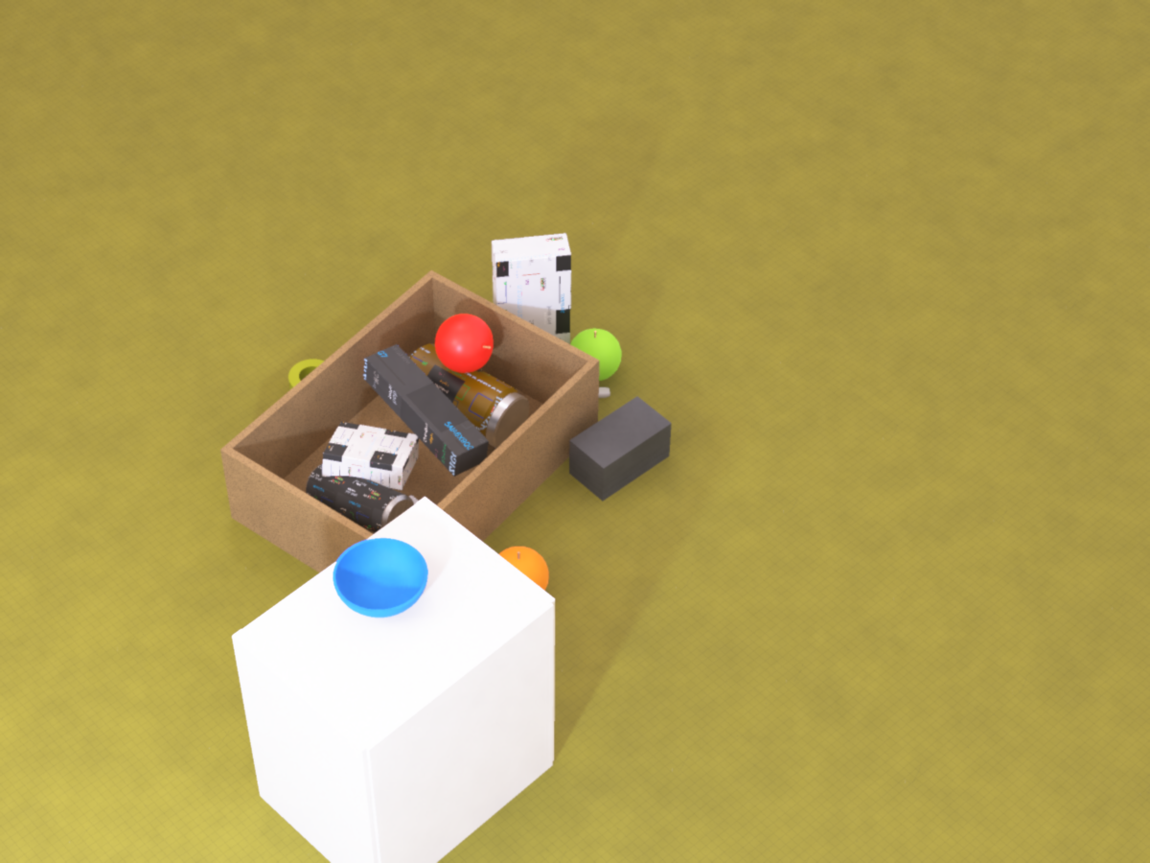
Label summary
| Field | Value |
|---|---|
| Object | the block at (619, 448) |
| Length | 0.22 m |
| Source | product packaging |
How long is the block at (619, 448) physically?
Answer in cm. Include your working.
Real size = 22.0 cm (from the question)
Answer: 22.0 cm
